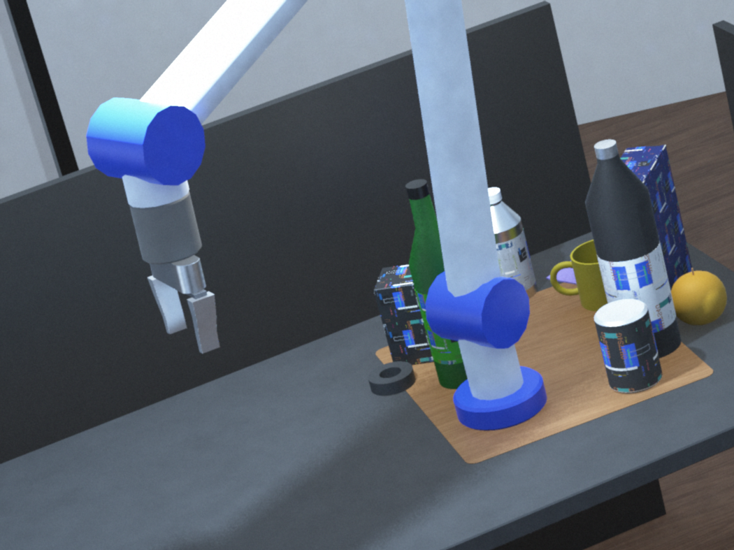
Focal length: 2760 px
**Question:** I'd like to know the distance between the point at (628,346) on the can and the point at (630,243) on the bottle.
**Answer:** About 0.14m, straight-line.

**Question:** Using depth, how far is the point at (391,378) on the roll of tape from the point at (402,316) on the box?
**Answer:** Just about 0.09m.

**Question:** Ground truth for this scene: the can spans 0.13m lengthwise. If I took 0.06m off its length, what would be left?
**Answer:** Going by the figure you gave, it's 0.07m.

